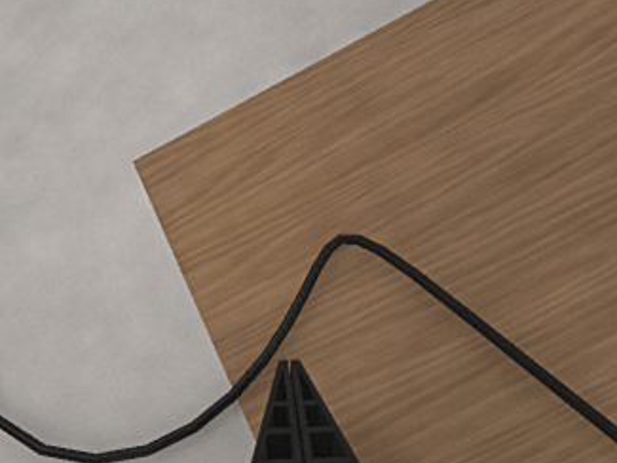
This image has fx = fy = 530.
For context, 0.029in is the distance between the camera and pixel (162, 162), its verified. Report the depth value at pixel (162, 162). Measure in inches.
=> It looks closer to 9in, so I'd double-check that 0.029in.
